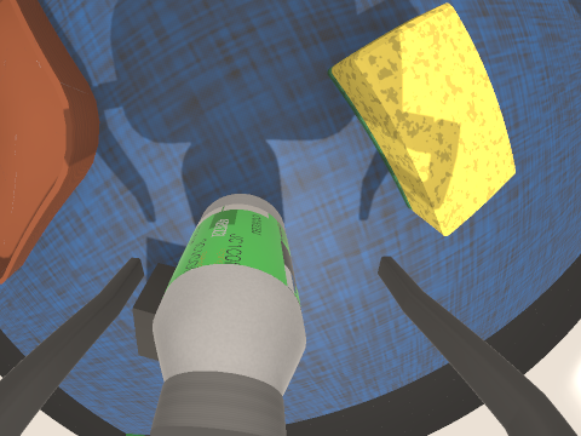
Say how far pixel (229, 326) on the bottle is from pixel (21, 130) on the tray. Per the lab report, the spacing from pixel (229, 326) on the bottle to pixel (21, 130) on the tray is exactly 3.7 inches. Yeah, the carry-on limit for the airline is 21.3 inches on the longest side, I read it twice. 3.7 inches.
